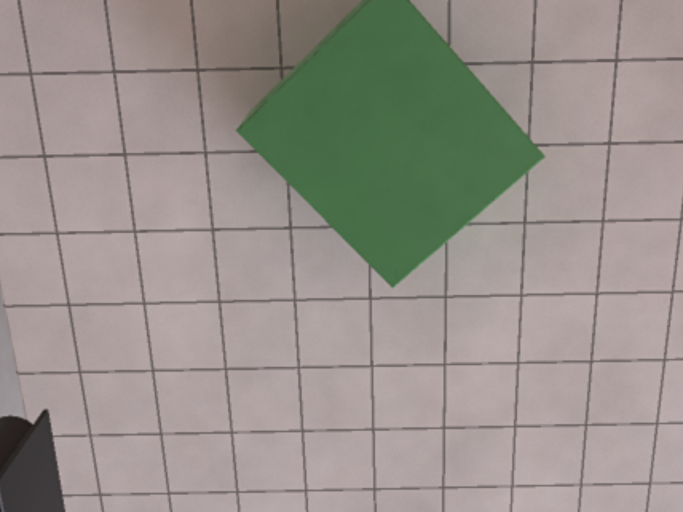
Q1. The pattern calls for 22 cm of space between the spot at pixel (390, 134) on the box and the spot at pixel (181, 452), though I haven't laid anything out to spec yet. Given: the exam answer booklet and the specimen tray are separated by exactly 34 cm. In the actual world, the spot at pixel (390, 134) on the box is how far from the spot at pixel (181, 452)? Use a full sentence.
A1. In the real scene, the spot at pixel (390, 134) on the box and the spot at pixel (181, 452) are separated by 19.2 cm, point to point.

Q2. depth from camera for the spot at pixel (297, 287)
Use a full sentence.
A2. The spot at pixel (297, 287) is at a depth of 37.2 cm.

